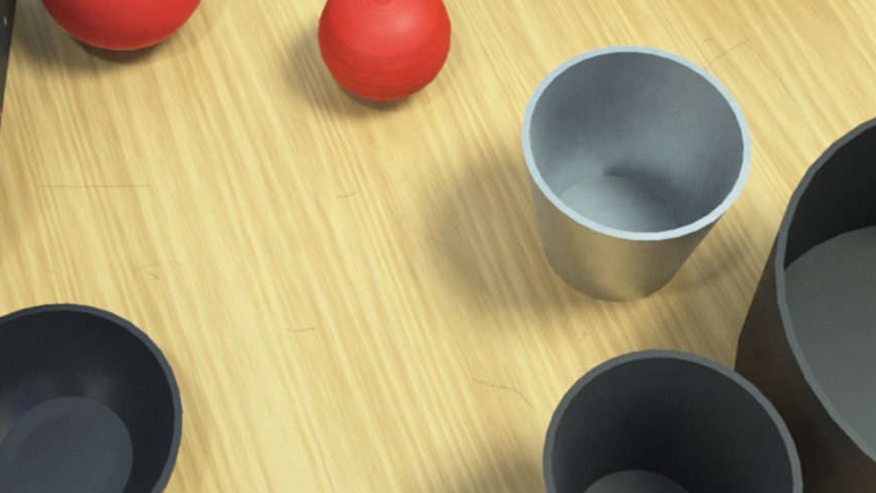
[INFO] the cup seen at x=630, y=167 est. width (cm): 9
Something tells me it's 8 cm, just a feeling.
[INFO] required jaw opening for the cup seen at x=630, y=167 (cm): 9
